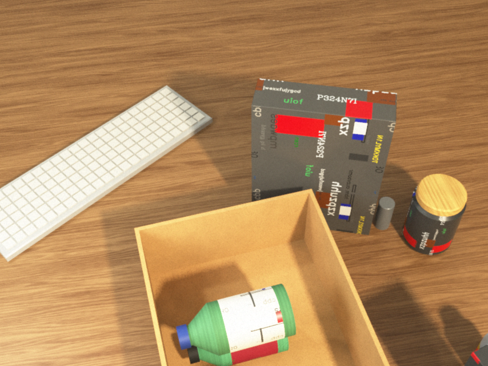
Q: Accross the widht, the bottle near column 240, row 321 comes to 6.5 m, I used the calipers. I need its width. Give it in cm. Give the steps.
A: 6.5 m can't be right, so I'll go by the picture.
Depth ≈ 79.3 cm
Edge pixels: (228, 297), (242, 349)
Size in the image = sqrt((242 - 228)^2 + (349 - 297)^2) = 54 px
Focal length ≈ 630 px
Real size = depth * size in the image / focal length = 79.3 * 54 / 630 = 6.8 cm
